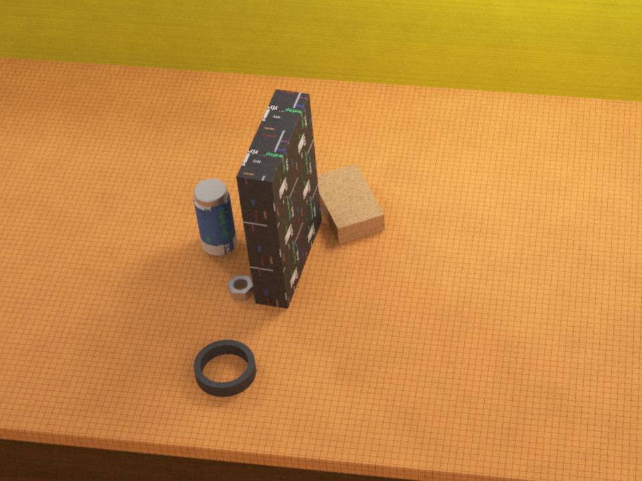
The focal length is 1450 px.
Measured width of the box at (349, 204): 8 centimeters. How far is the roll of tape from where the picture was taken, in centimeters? 192 centimeters
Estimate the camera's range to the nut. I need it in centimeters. 206 centimeters
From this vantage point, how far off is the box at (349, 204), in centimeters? 213 centimeters
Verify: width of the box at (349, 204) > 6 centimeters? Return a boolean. true
